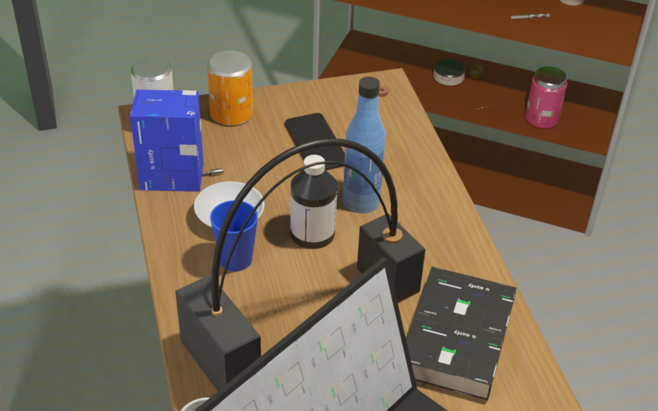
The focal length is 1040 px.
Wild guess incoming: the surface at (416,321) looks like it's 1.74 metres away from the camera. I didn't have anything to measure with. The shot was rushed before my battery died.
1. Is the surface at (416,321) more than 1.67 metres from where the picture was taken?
No.
